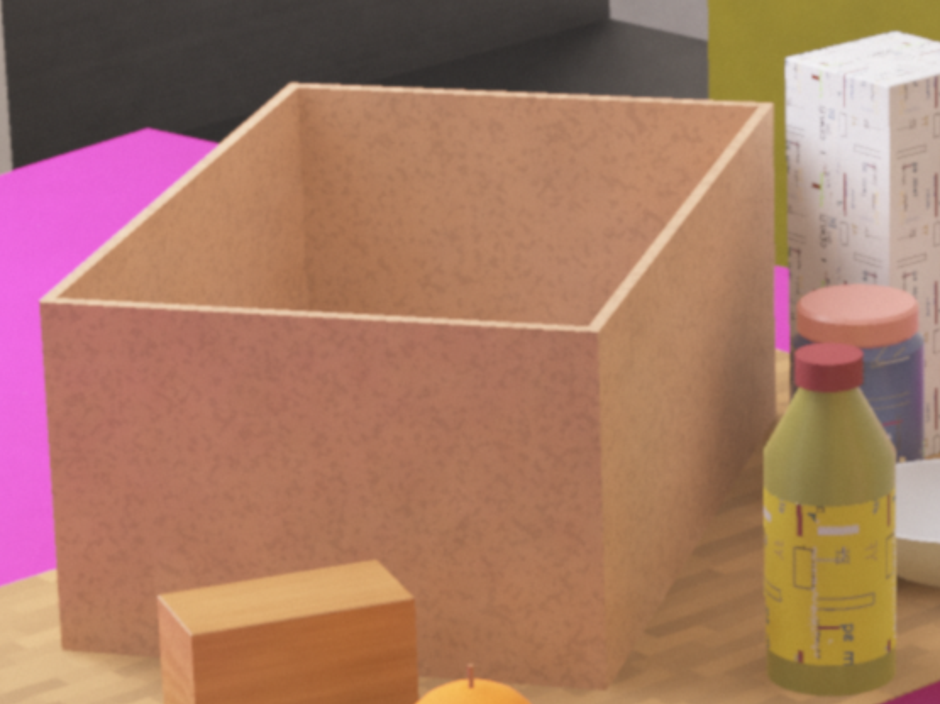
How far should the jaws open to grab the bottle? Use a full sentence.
The width of the bottle is 6 centimeters.
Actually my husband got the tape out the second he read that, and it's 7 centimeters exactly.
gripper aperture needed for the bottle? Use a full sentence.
The span of the bottle from edge to edge is 7 centimeters.
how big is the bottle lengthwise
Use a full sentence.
The true length of the bottle, not its pixel size, is 19 centimeters.
